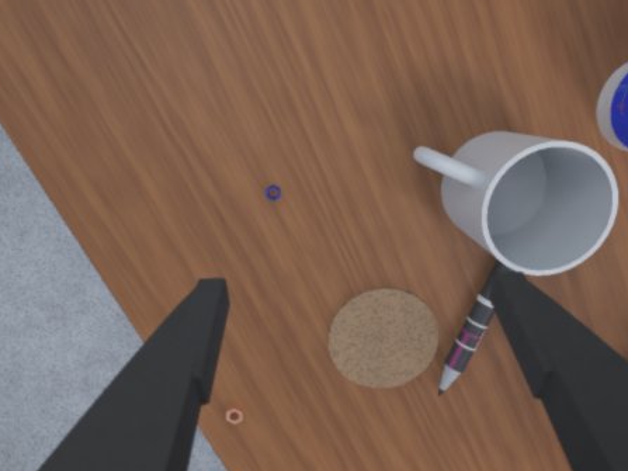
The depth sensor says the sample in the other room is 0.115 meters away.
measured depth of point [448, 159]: 0.267 meters.
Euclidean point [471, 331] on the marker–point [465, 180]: 0.139 meters.
